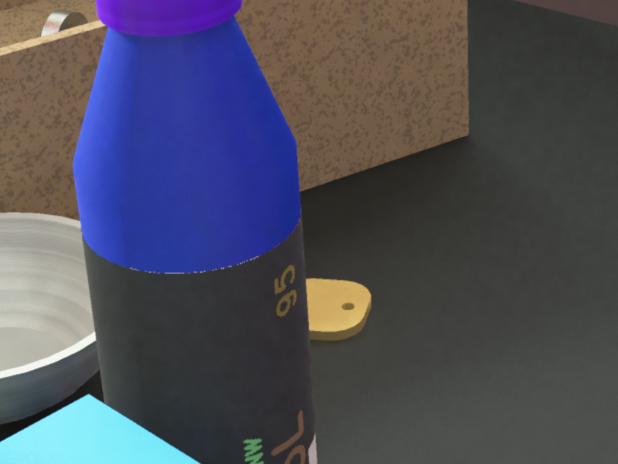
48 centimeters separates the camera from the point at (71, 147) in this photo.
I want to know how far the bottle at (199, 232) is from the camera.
33.3 centimeters
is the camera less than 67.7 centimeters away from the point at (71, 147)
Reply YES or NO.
YES
